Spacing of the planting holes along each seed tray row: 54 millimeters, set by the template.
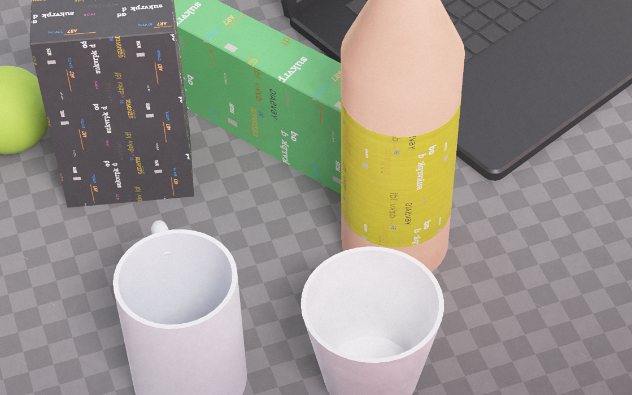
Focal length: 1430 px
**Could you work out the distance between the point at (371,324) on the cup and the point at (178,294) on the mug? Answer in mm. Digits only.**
131

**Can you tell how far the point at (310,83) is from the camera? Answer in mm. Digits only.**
998

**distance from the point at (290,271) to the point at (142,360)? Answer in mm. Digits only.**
160

